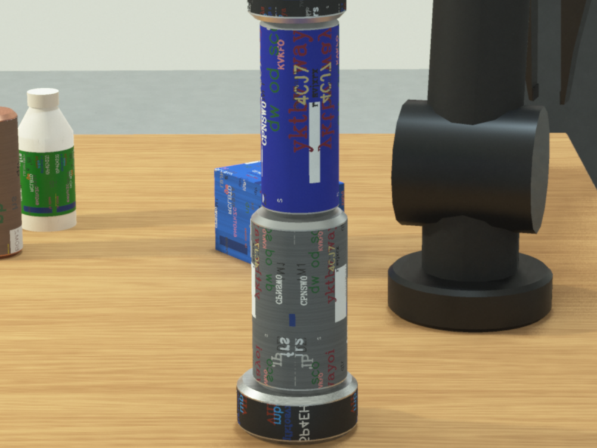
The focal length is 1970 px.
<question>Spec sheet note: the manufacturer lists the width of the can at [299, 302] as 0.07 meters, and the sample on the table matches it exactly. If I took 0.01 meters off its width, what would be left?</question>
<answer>0.06 meters</answer>
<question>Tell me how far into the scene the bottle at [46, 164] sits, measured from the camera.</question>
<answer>2.01 meters</answer>
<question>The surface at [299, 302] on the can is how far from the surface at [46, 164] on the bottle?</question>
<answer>0.64 meters</answer>
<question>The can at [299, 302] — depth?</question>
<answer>1.42 meters</answer>
